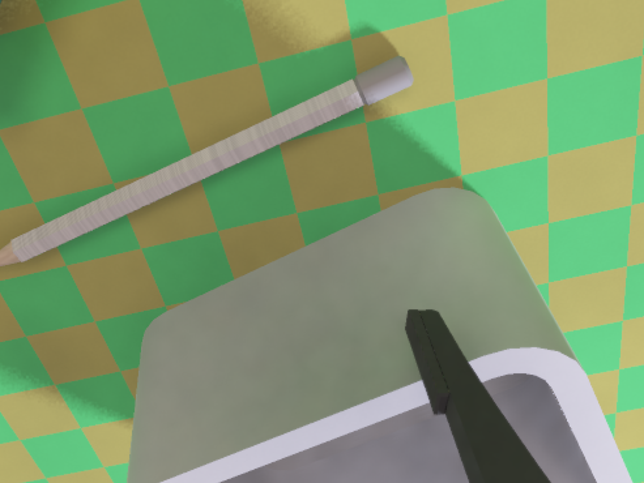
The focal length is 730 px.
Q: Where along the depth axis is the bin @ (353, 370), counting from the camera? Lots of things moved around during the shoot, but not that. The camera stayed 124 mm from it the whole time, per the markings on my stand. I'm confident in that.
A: 124 mm
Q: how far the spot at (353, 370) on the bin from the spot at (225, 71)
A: approx. 57 mm
